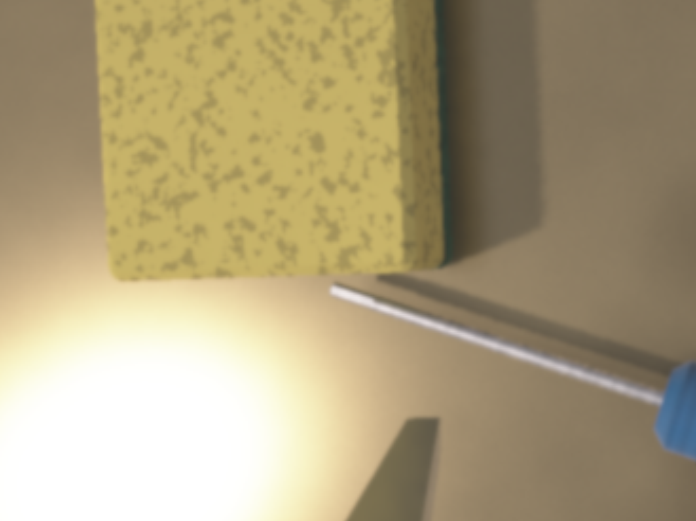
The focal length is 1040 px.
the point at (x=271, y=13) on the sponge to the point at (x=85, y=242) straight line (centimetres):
8
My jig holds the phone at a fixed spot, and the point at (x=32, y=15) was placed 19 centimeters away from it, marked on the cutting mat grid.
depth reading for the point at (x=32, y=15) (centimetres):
19
